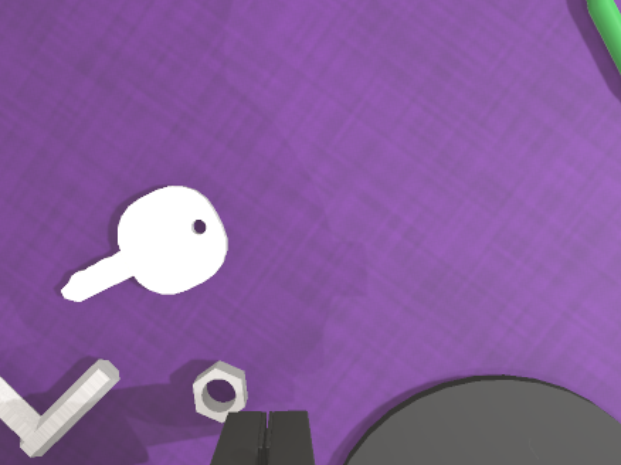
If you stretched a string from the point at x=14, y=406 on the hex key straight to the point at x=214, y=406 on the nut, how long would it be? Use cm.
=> 5.3 cm.
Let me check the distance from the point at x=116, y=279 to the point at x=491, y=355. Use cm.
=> 10.2 cm.
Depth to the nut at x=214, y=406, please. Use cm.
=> 15.7 cm.
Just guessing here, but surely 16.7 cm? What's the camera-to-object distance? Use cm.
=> 15.7 cm.
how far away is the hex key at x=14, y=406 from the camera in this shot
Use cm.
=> 15.6 cm.
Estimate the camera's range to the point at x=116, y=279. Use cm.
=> 15.5 cm.
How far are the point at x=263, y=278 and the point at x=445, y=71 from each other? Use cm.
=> 7.2 cm.
